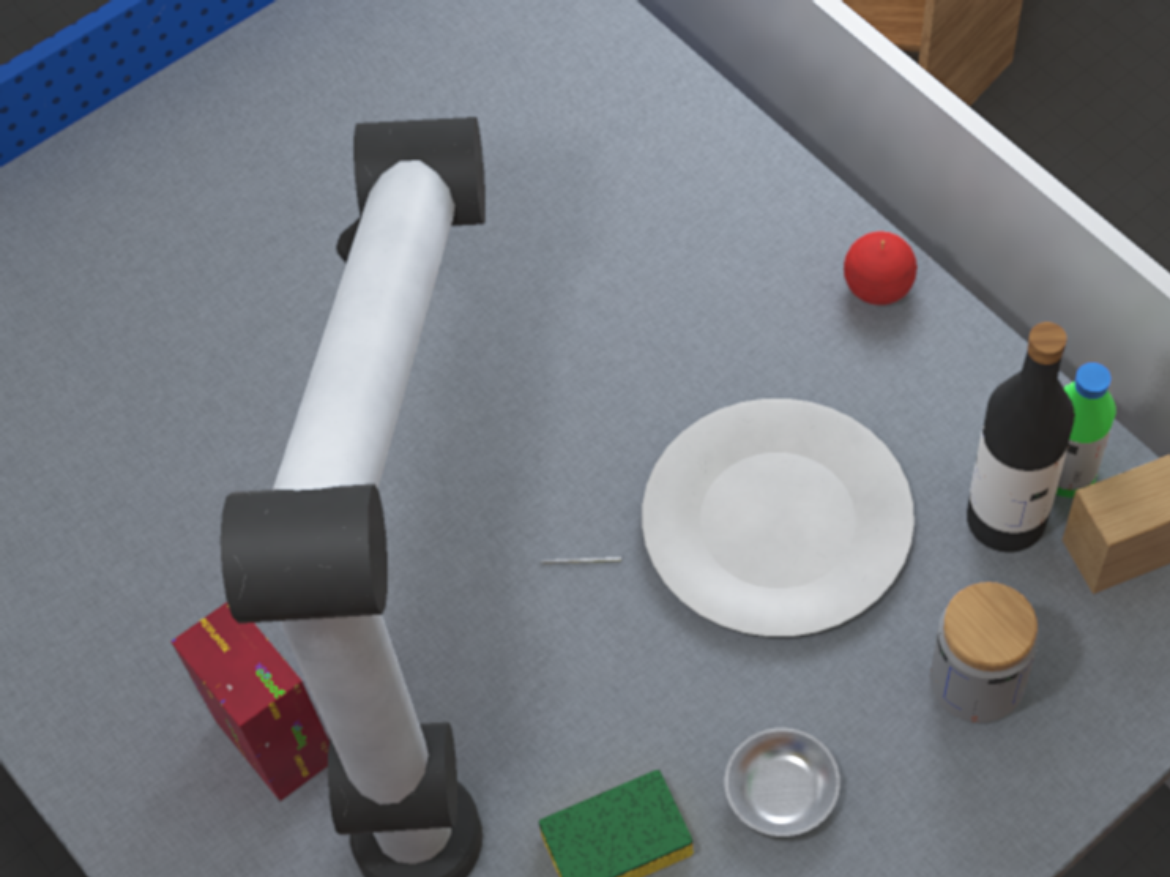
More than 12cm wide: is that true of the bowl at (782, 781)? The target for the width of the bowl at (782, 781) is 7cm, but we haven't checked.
No
